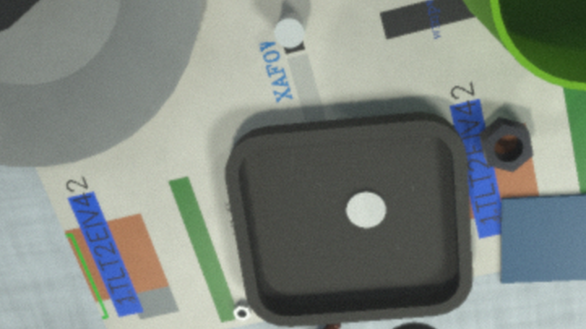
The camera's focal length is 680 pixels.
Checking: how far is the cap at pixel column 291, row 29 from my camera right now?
The z-distance from the camera to the cap at pixel column 291, row 29 is 35cm.
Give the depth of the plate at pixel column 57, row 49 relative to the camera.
In camera coordinates, the plate at pixel column 57, row 49 has a depth of 38cm.
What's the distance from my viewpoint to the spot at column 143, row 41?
The camera sees the spot at column 143, row 41 at a depth of 36.7cm.
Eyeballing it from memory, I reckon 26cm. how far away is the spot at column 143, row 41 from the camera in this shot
The depth of the spot at column 143, row 41 is 36.7cm.
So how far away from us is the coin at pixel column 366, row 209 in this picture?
The coin at pixel column 366, row 209 sits 40cm from the camera.
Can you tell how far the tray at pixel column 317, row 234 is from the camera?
The distance between the lens and the tray at pixel column 317, row 234 is 41.1cm.
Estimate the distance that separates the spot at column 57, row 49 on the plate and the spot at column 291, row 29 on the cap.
Taking depth into account, the spot at column 57, row 49 on the plate and the spot at column 291, row 29 on the cap are 13.3cm apart.
